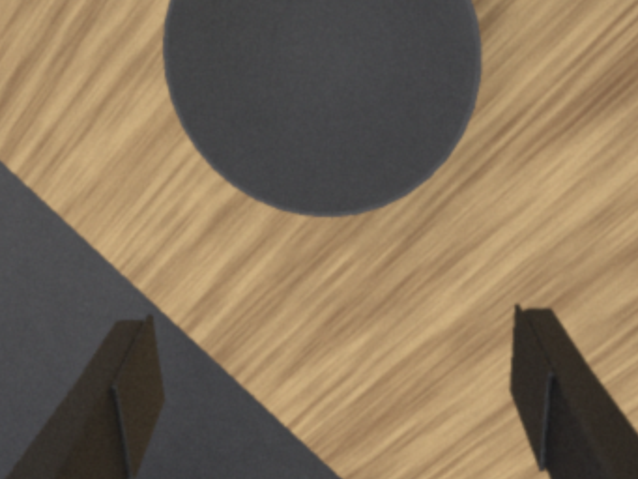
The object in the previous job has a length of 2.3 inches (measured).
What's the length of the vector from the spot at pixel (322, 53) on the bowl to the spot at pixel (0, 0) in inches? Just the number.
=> 9.5
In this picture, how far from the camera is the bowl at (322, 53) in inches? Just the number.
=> 15.3
